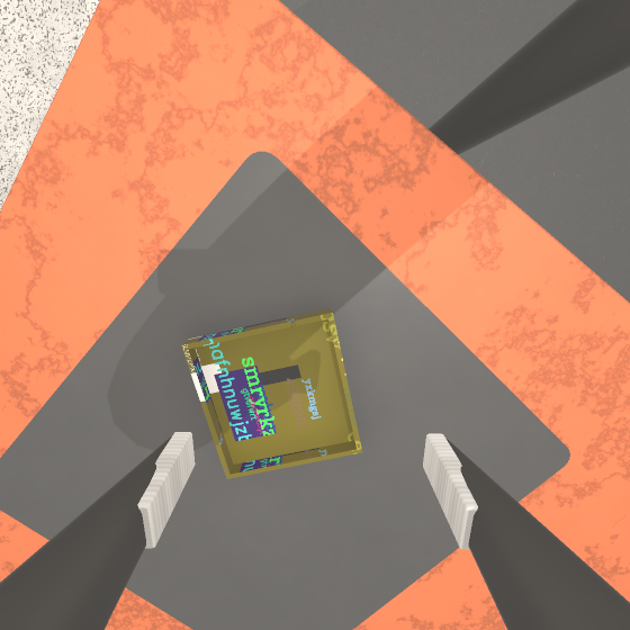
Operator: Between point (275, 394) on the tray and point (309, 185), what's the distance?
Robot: around 6.6 inches
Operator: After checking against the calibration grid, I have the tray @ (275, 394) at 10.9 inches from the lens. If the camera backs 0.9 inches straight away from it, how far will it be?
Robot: 11.8 inches
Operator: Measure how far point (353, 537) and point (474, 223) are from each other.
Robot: around 11.9 inches
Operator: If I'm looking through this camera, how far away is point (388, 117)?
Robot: around 9 inches
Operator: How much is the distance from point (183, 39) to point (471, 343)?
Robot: around 11.9 inches
